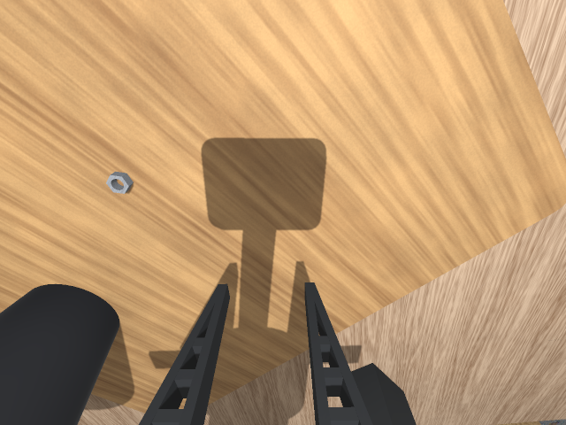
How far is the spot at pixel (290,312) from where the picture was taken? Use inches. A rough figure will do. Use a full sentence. The distance from the camera to the spot at pixel (290,312) is 7 inches.
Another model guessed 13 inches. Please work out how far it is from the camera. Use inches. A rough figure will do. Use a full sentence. The camera sees the spot at pixel (290,312) at a depth of 7 inches.
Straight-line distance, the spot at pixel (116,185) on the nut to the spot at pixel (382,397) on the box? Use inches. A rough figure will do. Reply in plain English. Straight-line distance, the spot at pixel (116,185) on the nut to the spot at pixel (382,397) on the box: 9 inches.
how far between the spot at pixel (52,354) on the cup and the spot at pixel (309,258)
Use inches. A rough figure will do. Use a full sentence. The Euclidean distance from the spot at pixel (52,354) on the cup to the spot at pixel (309,258) measures 6 inches.
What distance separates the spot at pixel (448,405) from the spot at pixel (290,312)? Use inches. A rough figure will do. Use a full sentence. The straight-line distance between the spot at pixel (448,405) and the spot at pixel (290,312) is 9 inches.
